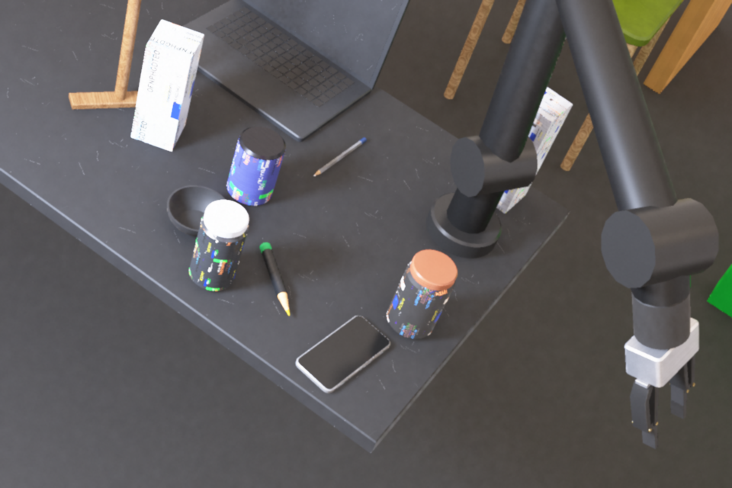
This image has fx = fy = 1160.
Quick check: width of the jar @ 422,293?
7 cm
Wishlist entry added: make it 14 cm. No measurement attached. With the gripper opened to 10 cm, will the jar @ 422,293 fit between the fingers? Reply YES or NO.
YES
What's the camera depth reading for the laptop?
211 cm
